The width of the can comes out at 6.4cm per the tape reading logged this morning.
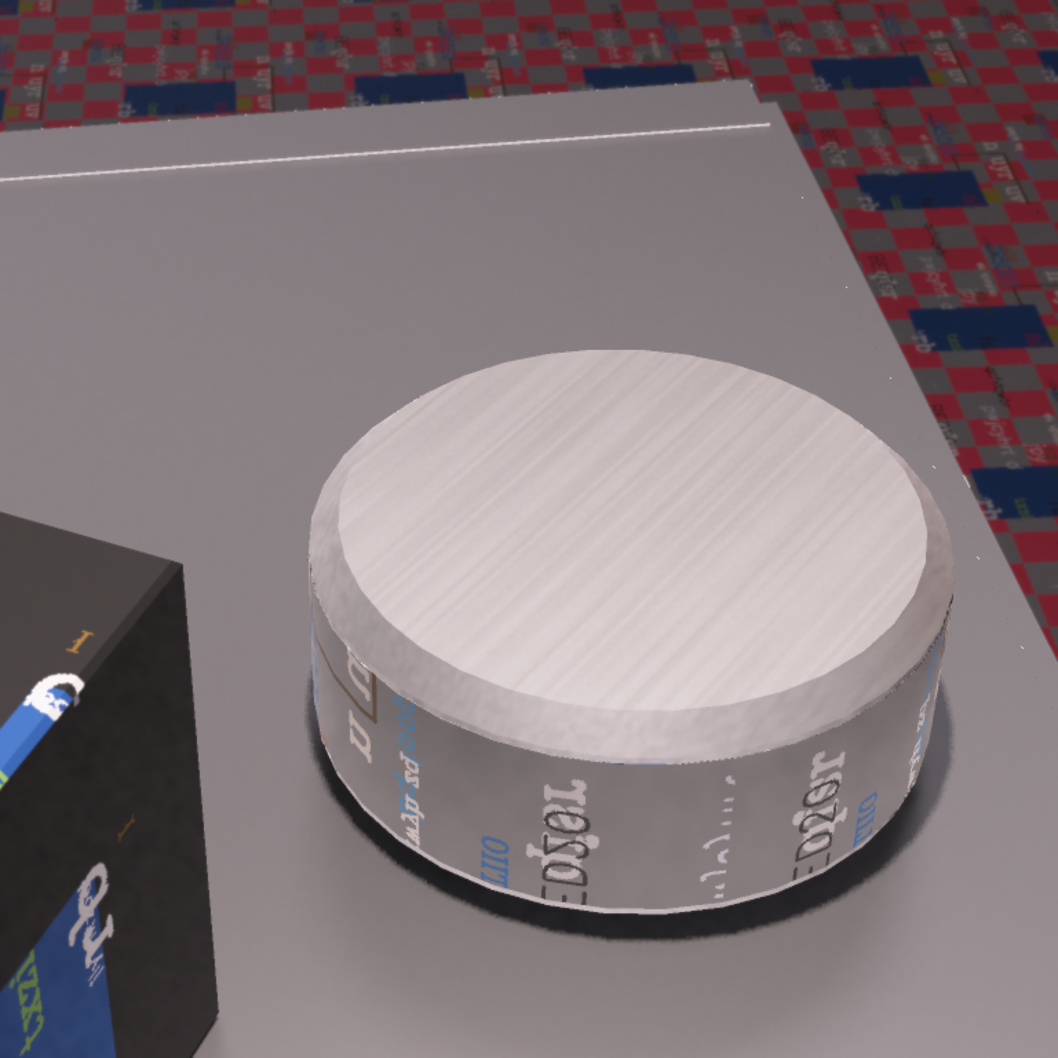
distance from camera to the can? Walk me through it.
True size = 6.4 cm (from the question)
Endpoints: (312, 631), (947, 631)
Apparent size = 947 − 312 = 635 px
Focal length ≈ 2490 px
Distance from the camera = focal length × true size ÷ apparent size = 2490 × 6.4 ÷ 635 = 25.1 cm
